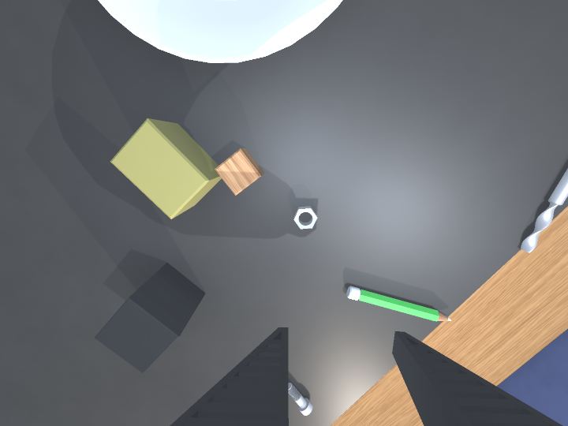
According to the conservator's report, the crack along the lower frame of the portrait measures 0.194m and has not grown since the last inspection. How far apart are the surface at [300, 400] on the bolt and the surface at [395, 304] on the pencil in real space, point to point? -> Straight line: 0.127m.
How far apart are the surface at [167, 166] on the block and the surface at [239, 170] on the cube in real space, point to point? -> The distance is about 0.046m.
